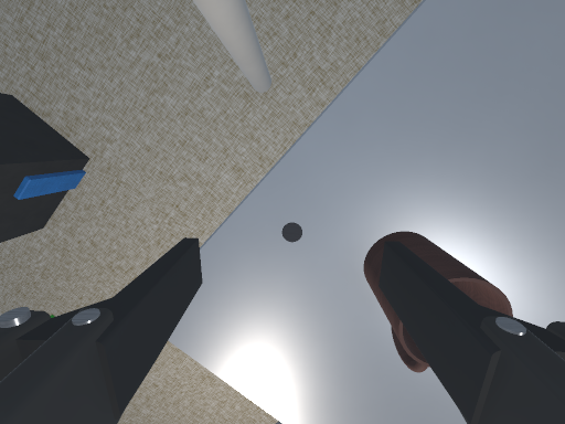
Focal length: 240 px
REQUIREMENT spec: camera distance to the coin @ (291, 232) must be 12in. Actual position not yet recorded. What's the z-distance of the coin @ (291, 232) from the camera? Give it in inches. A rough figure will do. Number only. 11
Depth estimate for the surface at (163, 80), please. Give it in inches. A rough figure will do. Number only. 44
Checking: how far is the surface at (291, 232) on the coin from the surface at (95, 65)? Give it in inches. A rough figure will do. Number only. 54
